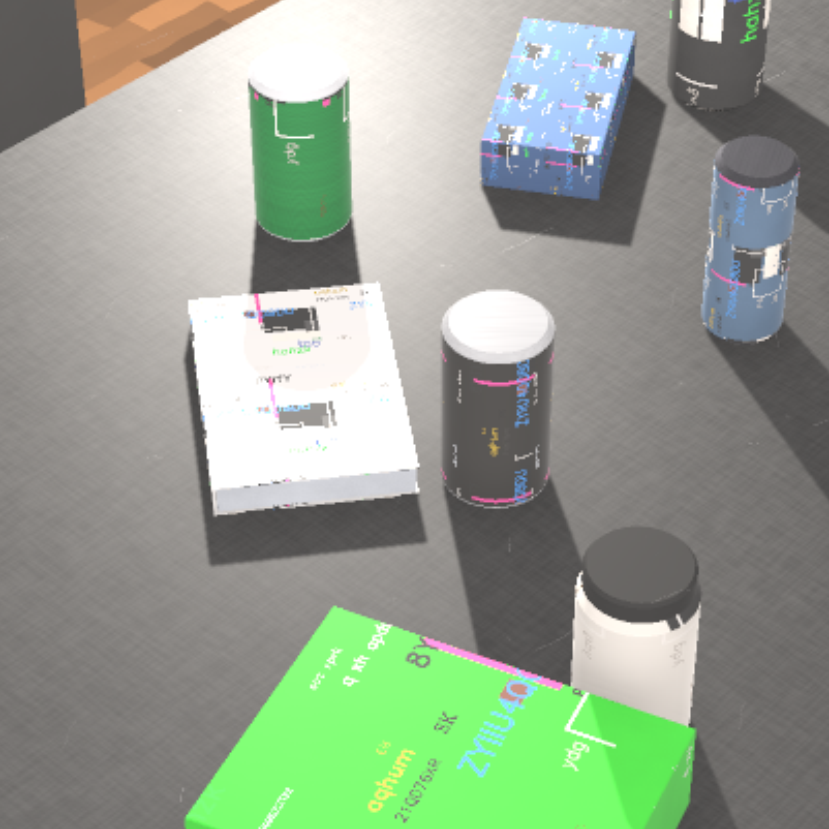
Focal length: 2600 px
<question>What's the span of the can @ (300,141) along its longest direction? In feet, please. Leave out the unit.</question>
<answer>0.4</answer>
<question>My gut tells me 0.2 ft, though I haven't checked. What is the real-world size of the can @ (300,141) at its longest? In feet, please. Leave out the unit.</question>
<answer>0.4</answer>
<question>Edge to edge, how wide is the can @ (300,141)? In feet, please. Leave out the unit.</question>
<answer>0.2</answer>
